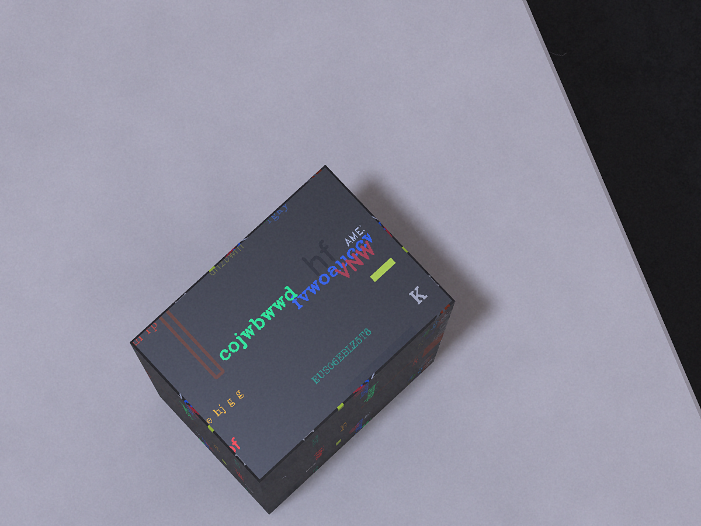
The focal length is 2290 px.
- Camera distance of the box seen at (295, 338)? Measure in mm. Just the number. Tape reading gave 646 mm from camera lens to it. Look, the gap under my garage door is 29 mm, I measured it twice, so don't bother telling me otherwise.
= 646
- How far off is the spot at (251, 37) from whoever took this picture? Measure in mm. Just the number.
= 792
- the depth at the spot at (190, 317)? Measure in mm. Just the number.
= 647
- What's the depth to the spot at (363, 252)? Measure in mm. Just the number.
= 651
